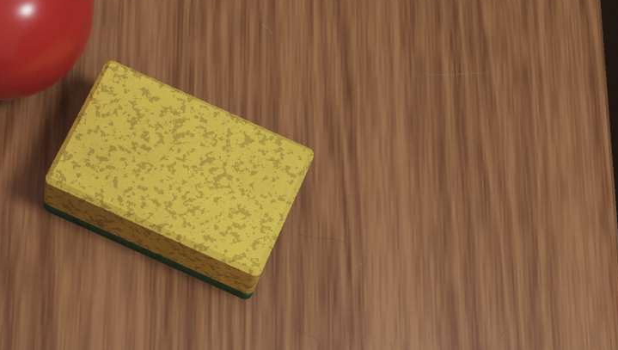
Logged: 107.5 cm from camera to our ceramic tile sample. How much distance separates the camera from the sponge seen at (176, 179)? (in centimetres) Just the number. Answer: 62.9
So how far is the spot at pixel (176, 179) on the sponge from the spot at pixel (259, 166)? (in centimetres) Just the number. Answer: 3.2
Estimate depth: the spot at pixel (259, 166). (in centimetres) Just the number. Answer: 63.7
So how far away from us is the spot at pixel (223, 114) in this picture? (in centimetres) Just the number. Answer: 64.3
